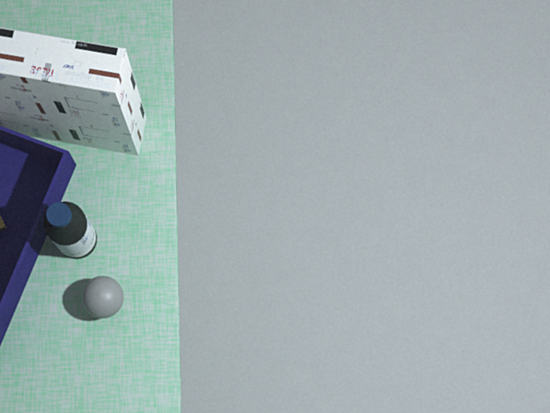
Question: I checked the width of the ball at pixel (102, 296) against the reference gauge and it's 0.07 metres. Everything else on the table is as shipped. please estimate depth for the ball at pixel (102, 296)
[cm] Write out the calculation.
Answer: Physical size ~ 7.0 cm (from the question)
Edges: (81, 297), (123, 297)
Size in the image = 123 - 81 = 42 px
Focal length ~ 1220 px
Depth = focal length * physical size / size in the image = 1220 * 7.0 / 42 = 203.3 cm
